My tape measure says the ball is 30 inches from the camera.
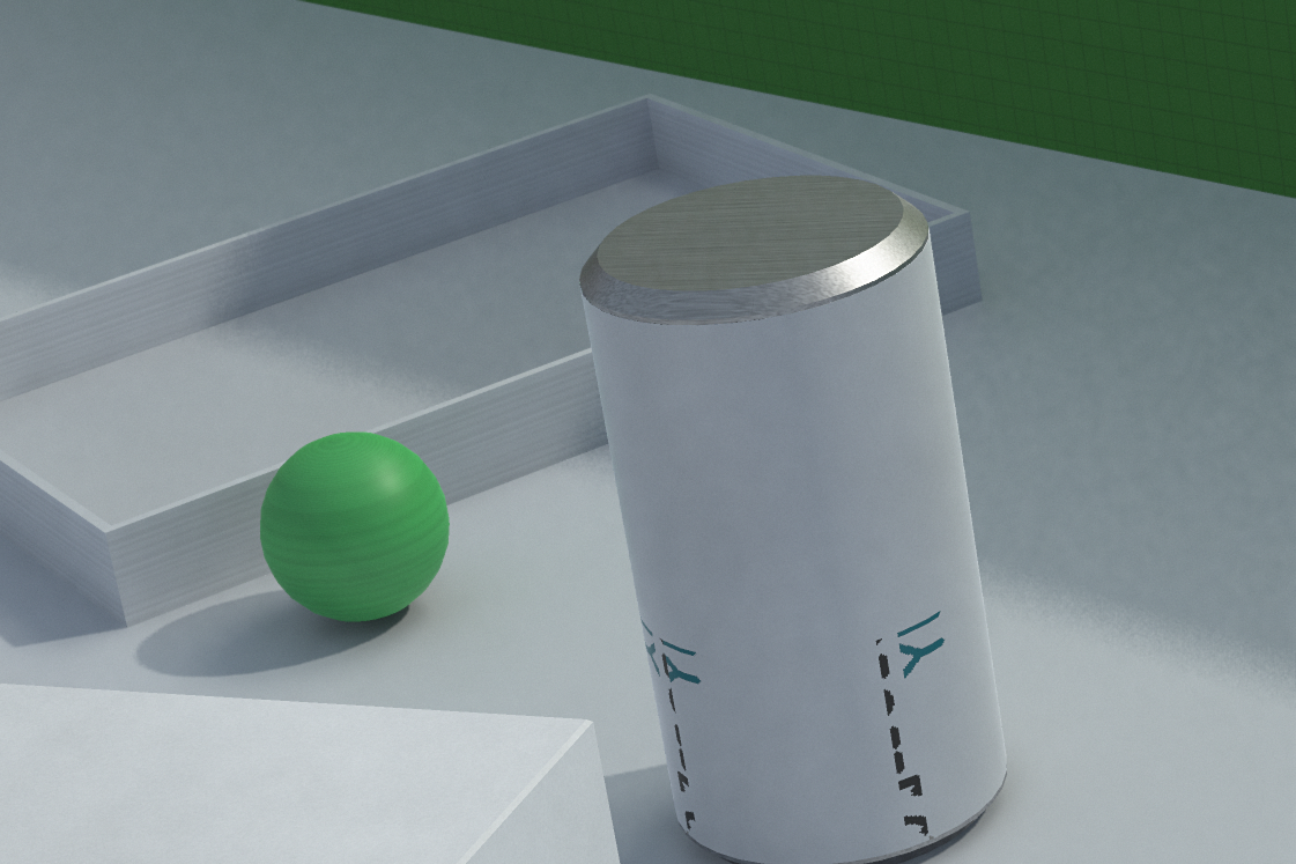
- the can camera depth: 25 inches
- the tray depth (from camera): 35.8 inches
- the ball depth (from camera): 30 inches
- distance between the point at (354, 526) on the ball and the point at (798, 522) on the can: 5.8 inches
